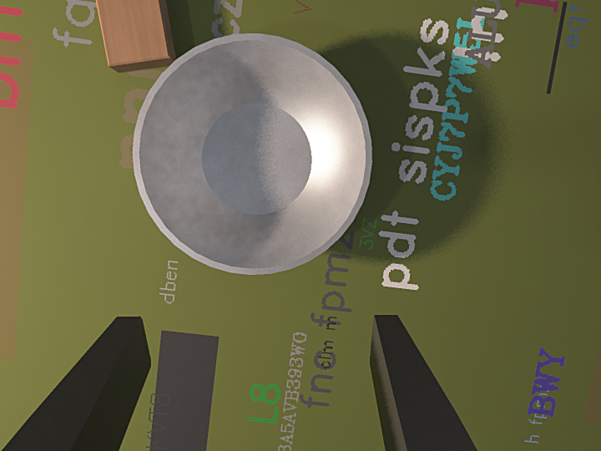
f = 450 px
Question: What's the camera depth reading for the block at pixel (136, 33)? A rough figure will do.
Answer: The block at pixel (136, 33) sits about 22 cm away.

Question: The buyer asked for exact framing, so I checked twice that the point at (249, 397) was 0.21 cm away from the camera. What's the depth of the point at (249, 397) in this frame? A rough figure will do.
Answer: 0.21 cm can't be right. It looks like about 26 cm.

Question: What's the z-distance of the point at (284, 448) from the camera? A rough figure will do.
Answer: 26 cm, roughly.

